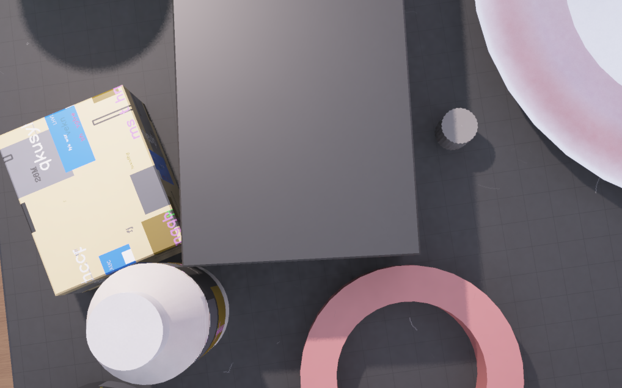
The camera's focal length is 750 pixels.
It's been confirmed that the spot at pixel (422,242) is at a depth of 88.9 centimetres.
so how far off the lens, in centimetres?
88.9 cm.

